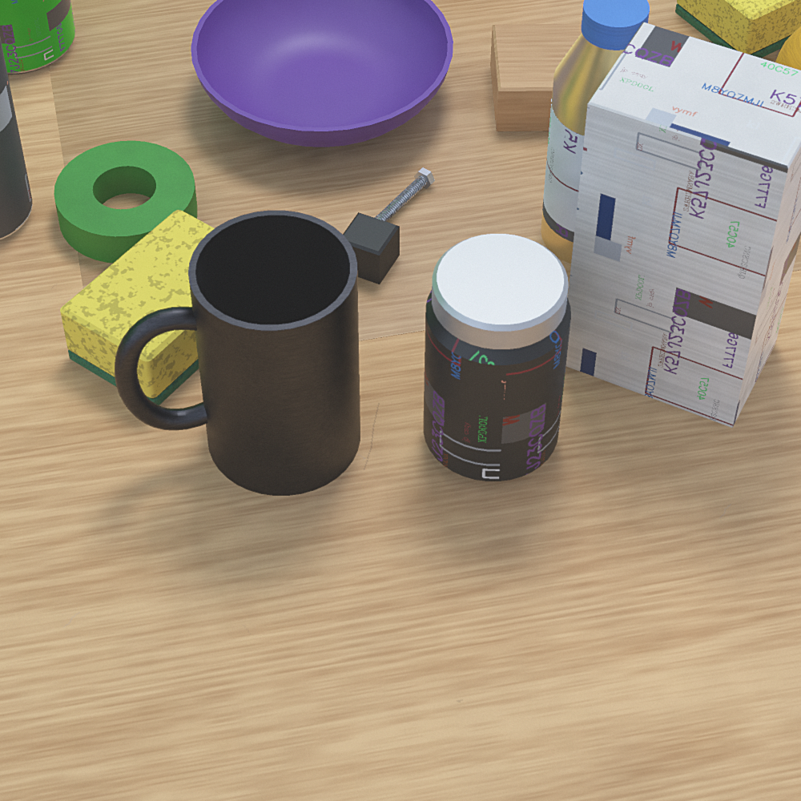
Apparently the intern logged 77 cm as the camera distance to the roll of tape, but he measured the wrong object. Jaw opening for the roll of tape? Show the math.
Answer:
Depth: about 94.7 cm
Opposite edges: (60, 228), (184, 161)
Size in pixels = sqrt((184 - 60)^2 + (228 - 161)^2) = 141 px
Focal length: about 1870 px
Real size = depth * size in pixels / focal length = 94.7 * 141 / 1870 = 7.1 cm
